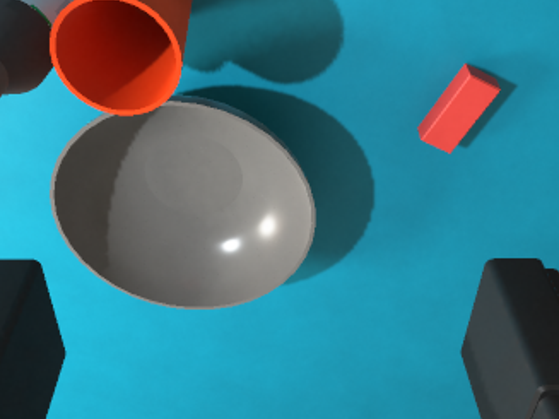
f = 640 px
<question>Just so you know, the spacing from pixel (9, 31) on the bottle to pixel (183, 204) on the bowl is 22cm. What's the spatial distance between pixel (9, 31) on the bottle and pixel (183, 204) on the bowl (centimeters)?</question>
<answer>22 centimetres</answer>
